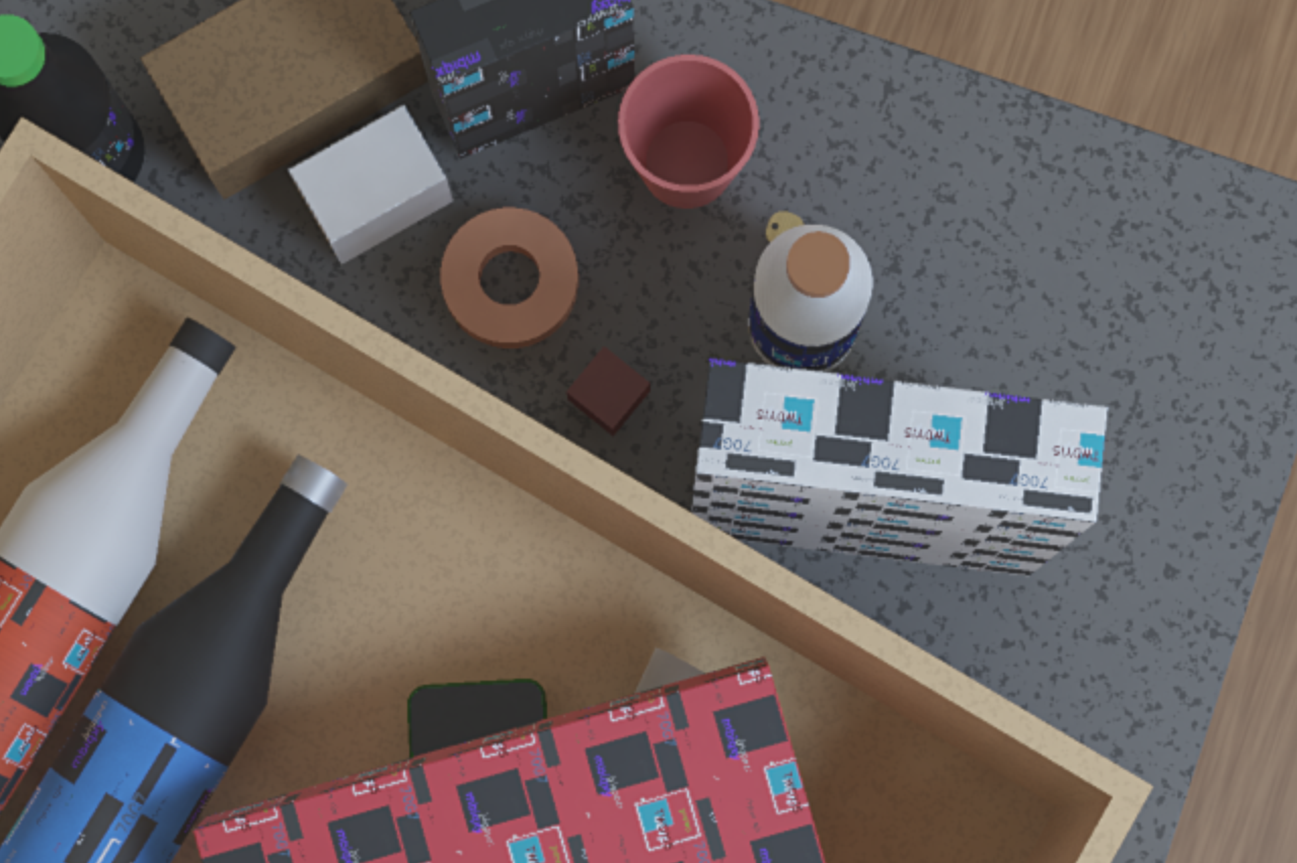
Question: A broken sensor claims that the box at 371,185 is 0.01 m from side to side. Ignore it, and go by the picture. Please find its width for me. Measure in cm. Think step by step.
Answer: Depth ≈ 172.3 cm
Edge pixels: (314, 217), (428, 152)
Apparent span = sqrt((428 - 314)^2 + (217 - 152)^2) = 131 px
Focal length ≈ 3380 px
Physical span = depth * apparent span / focal length = 172.3 * 131 / 3380 = 6.7 cm
